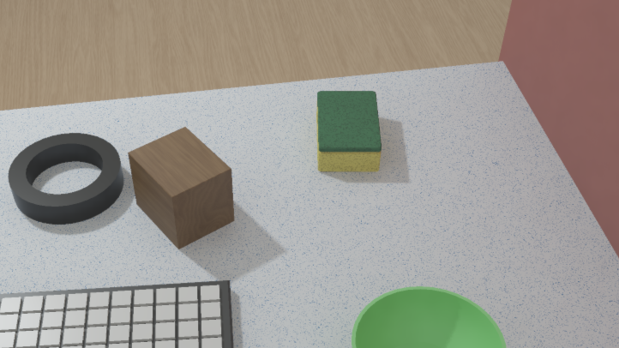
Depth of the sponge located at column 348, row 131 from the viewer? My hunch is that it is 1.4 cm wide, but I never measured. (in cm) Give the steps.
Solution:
Physical size ≈ 6.2 cm
Edges: (316, 131), (379, 131)
Size in the image = 379 - 316 = 63 px
Focal length ≈ 840 px
Depth = focal length · physical size / size in the image = 840 · 6.2 / 63 = 82.7 cm
